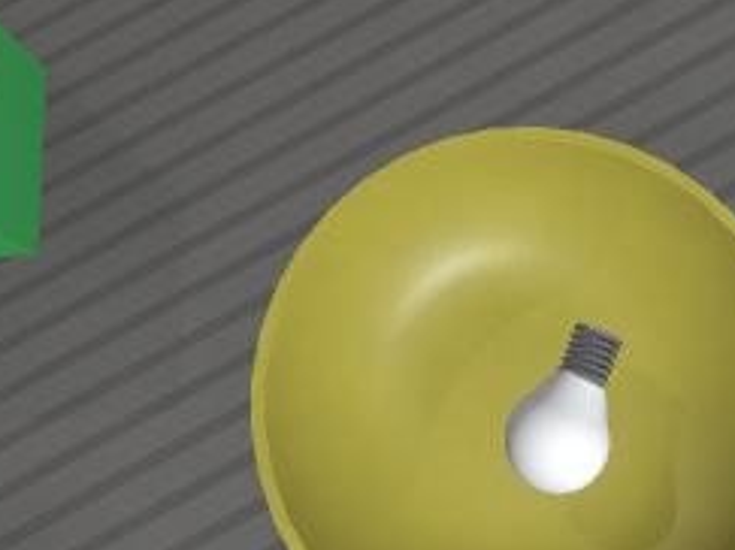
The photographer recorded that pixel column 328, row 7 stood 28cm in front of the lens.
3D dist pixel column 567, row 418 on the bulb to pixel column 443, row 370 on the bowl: 3.7cm
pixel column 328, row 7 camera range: 28cm
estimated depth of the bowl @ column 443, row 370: 25.6cm
